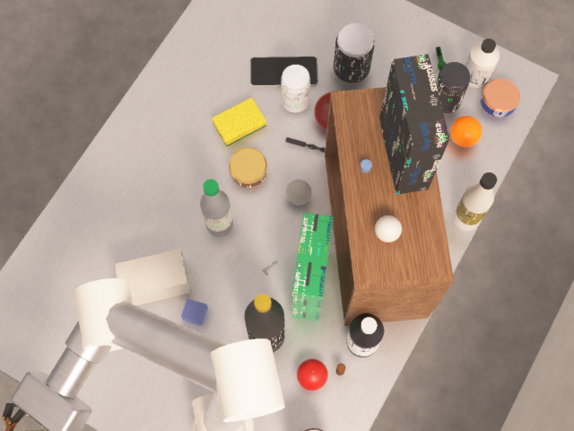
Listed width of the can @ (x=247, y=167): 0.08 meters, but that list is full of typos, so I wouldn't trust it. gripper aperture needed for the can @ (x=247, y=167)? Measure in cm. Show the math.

Depth ≈ 192.2 cm
Opposite edges: (229, 167), (266, 167)
Size in the image = 266 - 229 = 37 px
Focal length ≈ 880 px
Actual size = depth * size in the image / focal length = 192.2 * 37 / 880 = 8.1 cm
